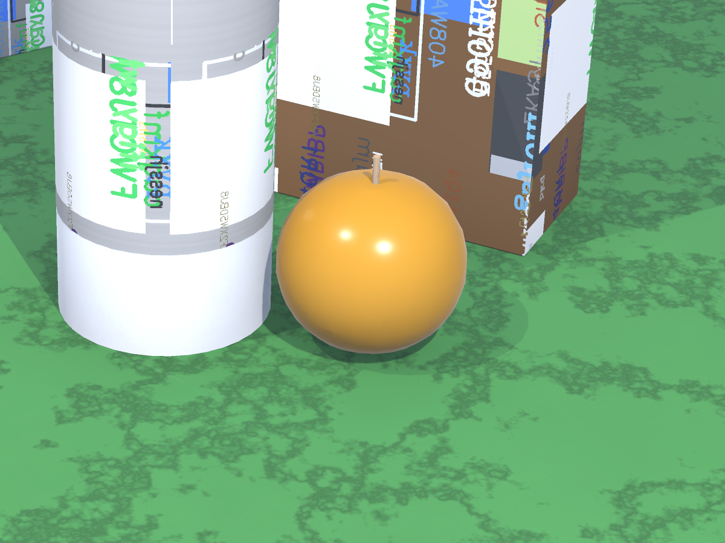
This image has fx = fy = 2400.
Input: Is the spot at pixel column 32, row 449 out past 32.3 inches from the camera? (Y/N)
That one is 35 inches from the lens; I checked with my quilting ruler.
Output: Y
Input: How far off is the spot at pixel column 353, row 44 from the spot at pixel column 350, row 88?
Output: 0.8 inches
